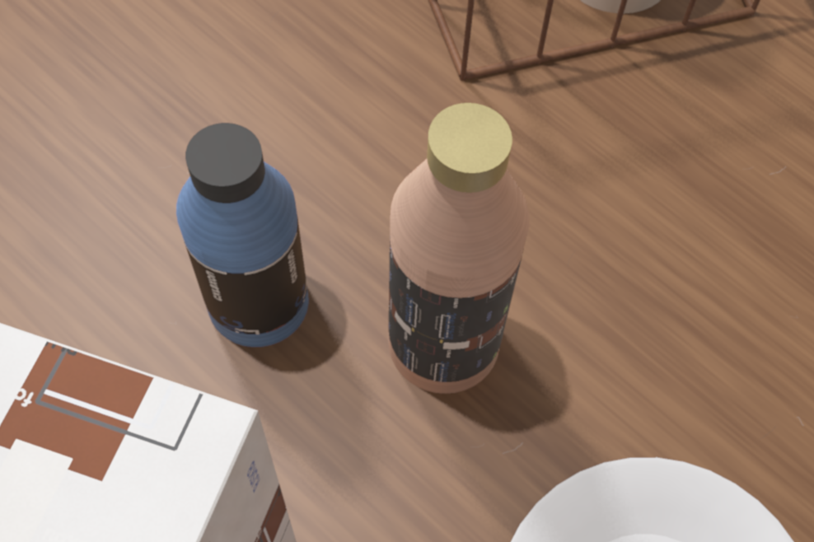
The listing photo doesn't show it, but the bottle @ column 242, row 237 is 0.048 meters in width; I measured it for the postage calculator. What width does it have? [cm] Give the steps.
Real span: about 4.8 cm, as given
Answer: 4.8 cm
